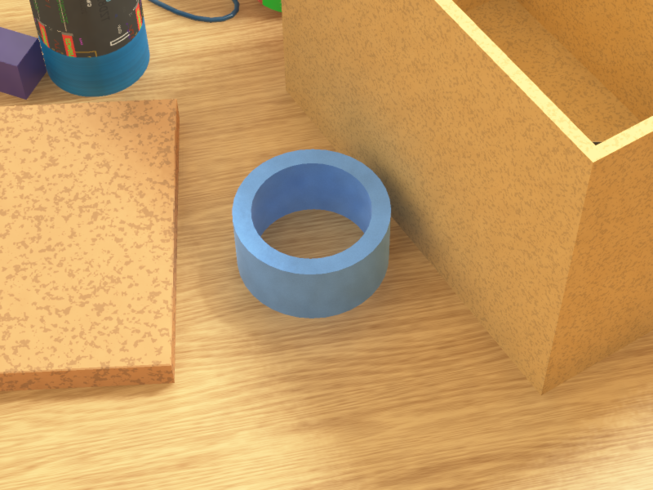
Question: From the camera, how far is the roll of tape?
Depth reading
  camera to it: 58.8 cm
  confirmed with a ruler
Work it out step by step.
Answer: Depth: about 58.8 cm (given)
Answer: 58.8 cm
